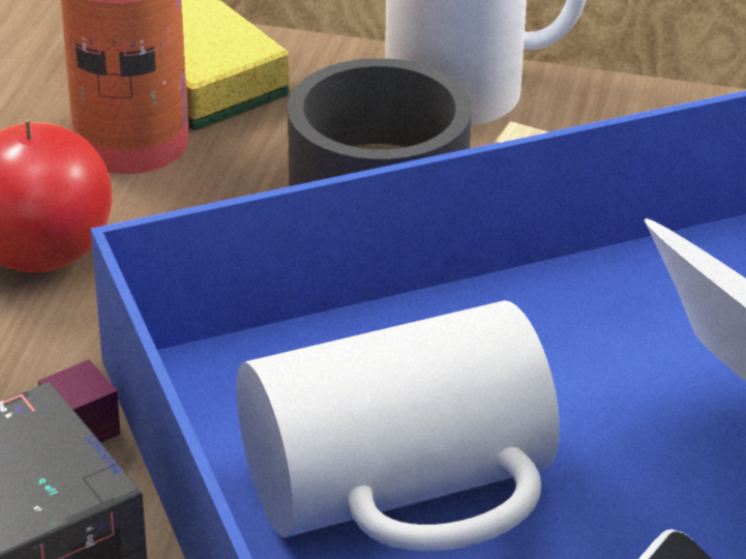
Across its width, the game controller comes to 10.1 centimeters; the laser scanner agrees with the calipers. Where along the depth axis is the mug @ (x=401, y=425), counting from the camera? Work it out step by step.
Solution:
Physical size ≈ 12.7 cm
Endpoints: (253, 478), (557, 406)
Apparent size = √((557 - 253)² + (478 - 406)²) = 312 px
Focal length ≈ 2030 px
Depth = focal length · physical size / apparent size = 2030 · 12.7 / 312 = 82.6 cm
